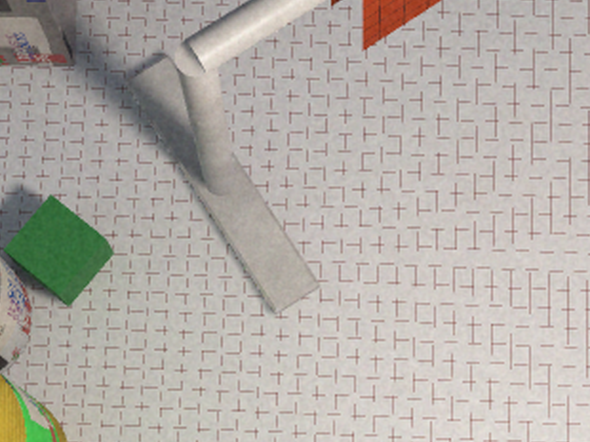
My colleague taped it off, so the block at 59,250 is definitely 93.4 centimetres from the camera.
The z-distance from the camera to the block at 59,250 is 93.4 centimetres.
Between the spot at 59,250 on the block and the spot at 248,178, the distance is 11.5 centimetres.
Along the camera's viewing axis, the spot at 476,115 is 99 centimetres out.
